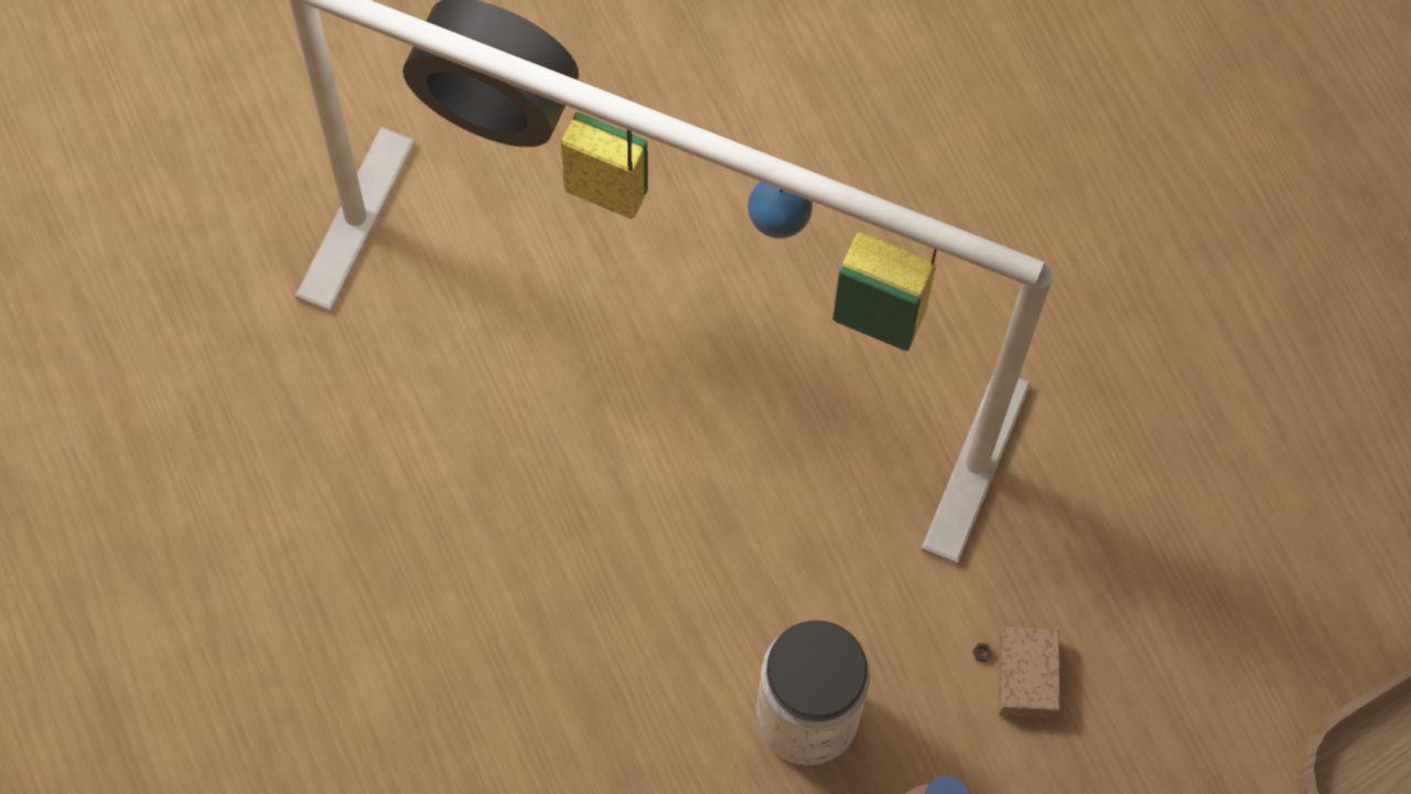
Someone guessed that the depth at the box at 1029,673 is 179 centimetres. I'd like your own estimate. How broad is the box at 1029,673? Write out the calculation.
Distance: about 214.7 cm
Endpoints: (999, 672), (1058, 672)
Apparent span = 1058 - 999 = 59 px
Focal length: about 2860 px
Physical span = distance * apparent span / focal length = 214.7 * 59 / 2860 = 4.4 cm
